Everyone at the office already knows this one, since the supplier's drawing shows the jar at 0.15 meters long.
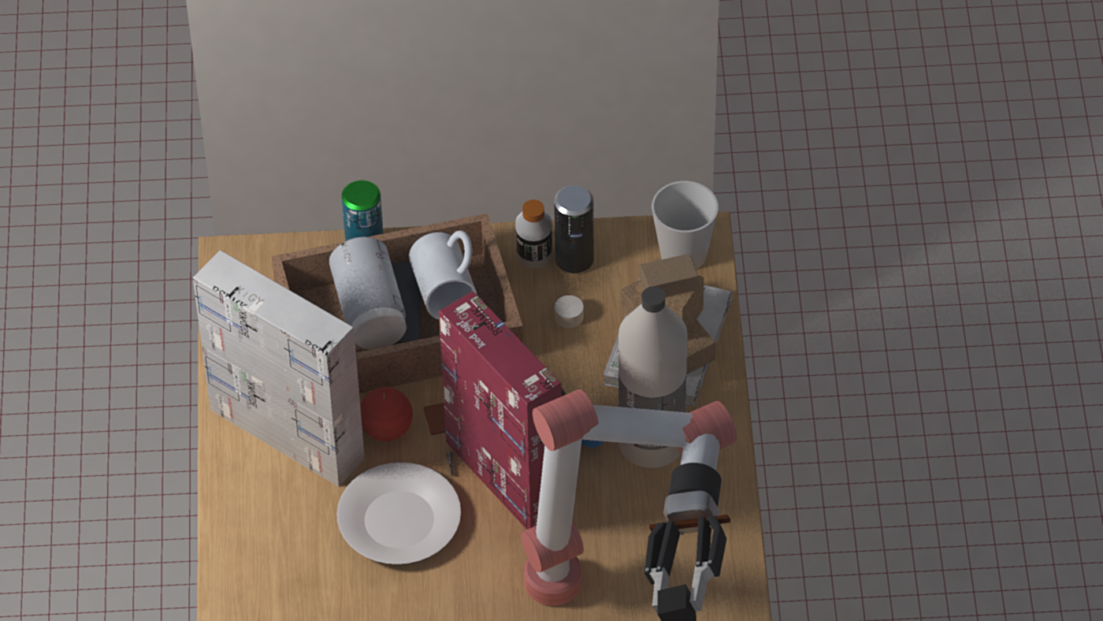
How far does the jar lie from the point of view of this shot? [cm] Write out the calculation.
True size = 15.0 cm, as given
Edge pixels: (353, 239), (383, 346)
Size in the image = √((383 - 353)² + (346 - 239)²) = 111 px
Focal length ≈ 4020 px
Distance from the camera = focal length · true size / size in the image = 4020 · 15.0 / 111 = 543.2 cm
